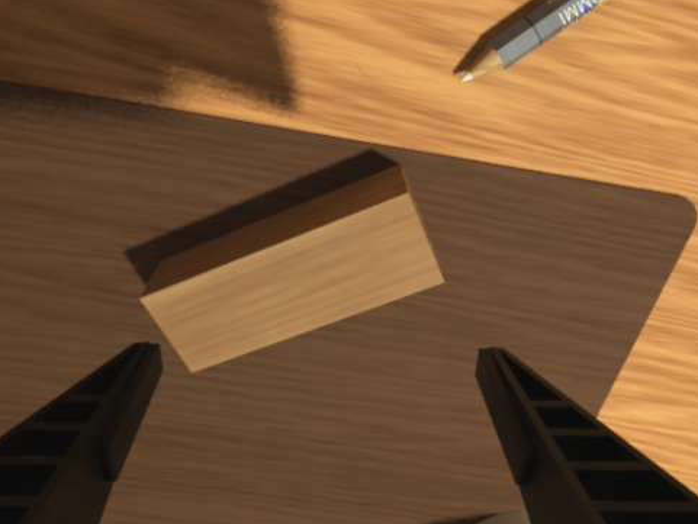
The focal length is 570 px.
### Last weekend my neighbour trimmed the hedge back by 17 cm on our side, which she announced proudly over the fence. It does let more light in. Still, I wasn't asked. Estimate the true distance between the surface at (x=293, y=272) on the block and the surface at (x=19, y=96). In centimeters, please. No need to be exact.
Measured point to point, the surface at (x=293, y=272) on the block and the surface at (x=19, y=96) are 11 cm apart.

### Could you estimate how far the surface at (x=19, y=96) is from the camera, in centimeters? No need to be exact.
The camera sees the surface at (x=19, y=96) at a depth of 19 cm.

